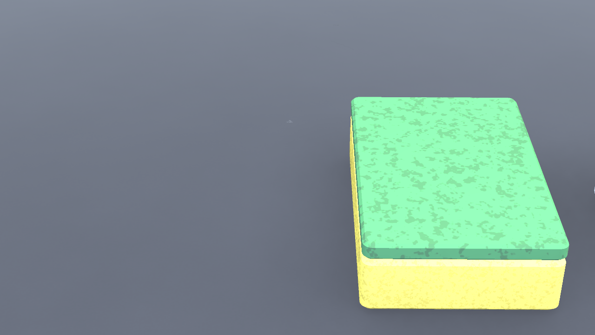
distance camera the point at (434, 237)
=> Its depth is about 318 mm.
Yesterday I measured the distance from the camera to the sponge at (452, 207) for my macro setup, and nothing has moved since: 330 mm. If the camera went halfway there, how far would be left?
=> Going by the figure you gave, it's 165 mm.
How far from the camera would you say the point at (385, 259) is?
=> 317 mm from the camera.
